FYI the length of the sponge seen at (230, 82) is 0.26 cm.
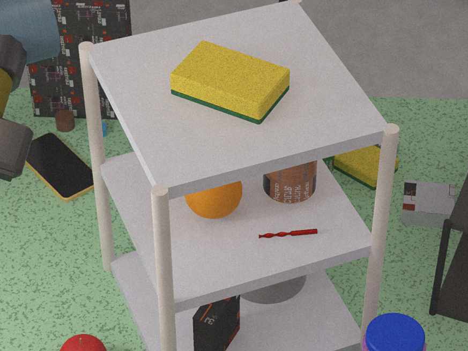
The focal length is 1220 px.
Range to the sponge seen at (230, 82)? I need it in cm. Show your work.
0.26 cm can't be right, so I'll go by the picture.
Actual size ~ 12.0 cm
Opposite edges: (178, 65), (280, 99)
Apparent size = sqrt((280 - 178)**2 + (99 - 65)**2) = 108 px
Depth = focal length * actual size / apparent size = 1220 * 12.0 / 108 = 135.6 cm
